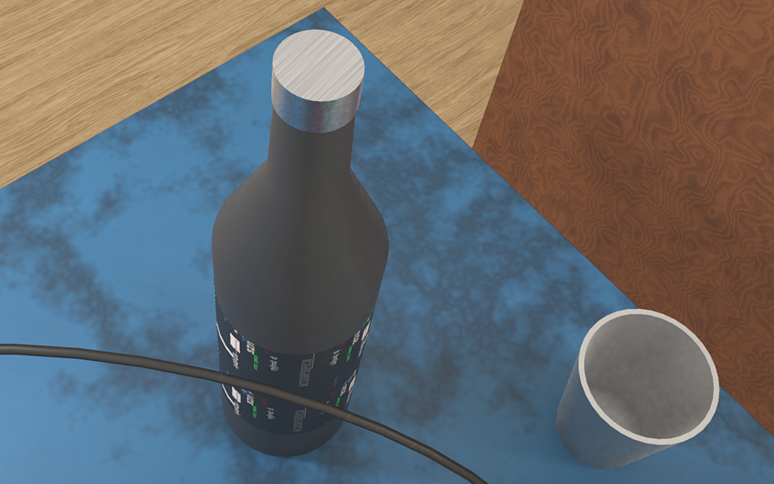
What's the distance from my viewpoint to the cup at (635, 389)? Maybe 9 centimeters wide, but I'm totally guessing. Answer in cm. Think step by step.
Actual size: about 9.5 cm
Edge pixels: (556, 414), (708, 352)
Apparent size = sqrt((708 - 556)^2 + (414 - 352)^2) = 164 px
Focal length: about 960 px
Depth = focal length * actual size / apparent size = 960 * 9.5 / 164 = 55.6 cm
